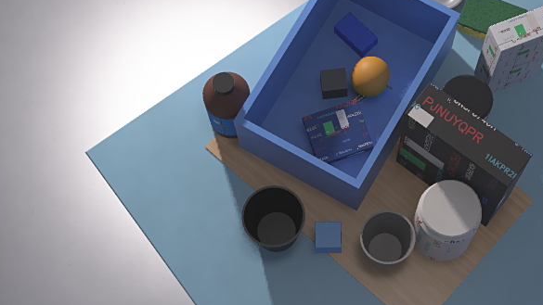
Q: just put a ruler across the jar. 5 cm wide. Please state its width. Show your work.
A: True size ≈ 5.0 cm (given)
There's nothing to calculate: the width is 5.0 cm.
